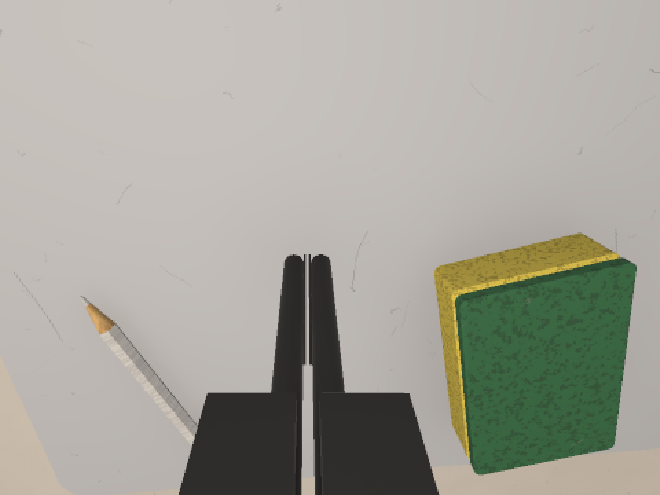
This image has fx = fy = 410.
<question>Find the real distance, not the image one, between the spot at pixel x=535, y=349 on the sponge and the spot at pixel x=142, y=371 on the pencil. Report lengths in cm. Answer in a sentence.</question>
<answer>The direct distance between the spot at pixel x=535, y=349 on the sponge and the spot at pixel x=142, y=371 on the pencil works out to 15.1 centimeters.</answer>
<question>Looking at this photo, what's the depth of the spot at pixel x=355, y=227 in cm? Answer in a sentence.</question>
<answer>The spot at pixel x=355, y=227 has a depth from the camera of 15.5 centimeters.</answer>
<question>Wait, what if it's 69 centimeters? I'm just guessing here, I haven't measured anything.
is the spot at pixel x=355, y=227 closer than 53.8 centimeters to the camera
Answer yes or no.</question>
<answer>yes</answer>
